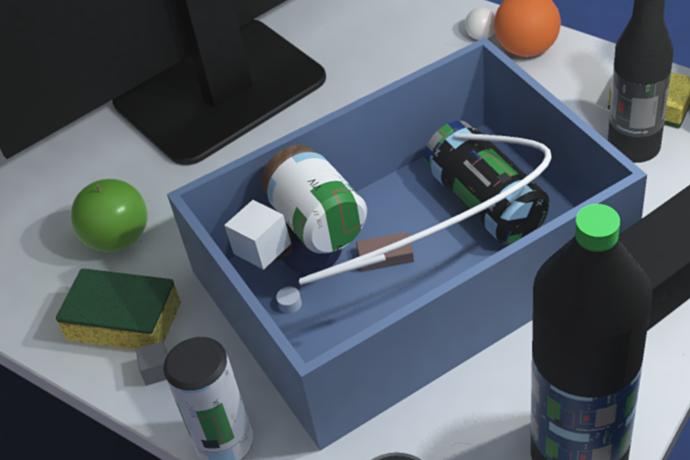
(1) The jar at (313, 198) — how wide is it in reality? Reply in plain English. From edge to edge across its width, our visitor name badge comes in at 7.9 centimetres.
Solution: My estimate is 6.7 centimetres.
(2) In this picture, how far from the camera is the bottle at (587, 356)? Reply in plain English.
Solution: Somewhere near 82 centimetres.
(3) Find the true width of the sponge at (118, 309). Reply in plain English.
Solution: Roughly 7.2 centimetres.
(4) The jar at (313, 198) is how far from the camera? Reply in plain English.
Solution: Estimated at 103.9 centimetres.
